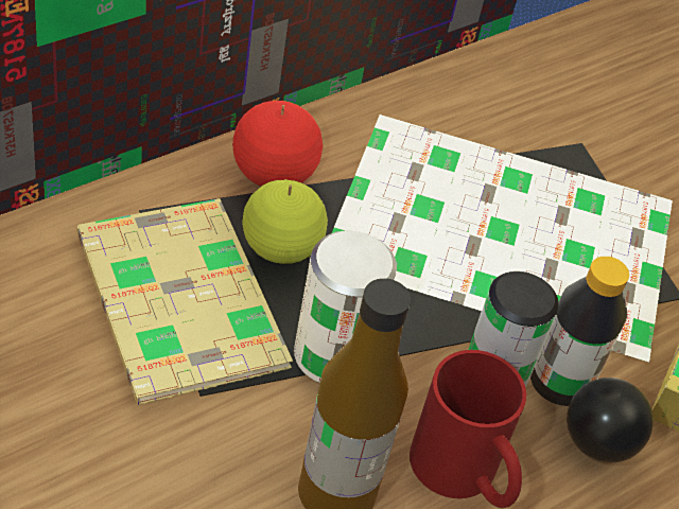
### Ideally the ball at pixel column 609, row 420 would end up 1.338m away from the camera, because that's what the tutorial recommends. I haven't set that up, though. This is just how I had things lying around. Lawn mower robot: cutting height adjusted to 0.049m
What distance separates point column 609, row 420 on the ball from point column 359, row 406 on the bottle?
0.236m

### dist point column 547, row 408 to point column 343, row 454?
0.239m

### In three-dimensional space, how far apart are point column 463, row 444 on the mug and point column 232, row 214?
0.335m

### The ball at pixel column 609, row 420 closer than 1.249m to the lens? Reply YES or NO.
YES

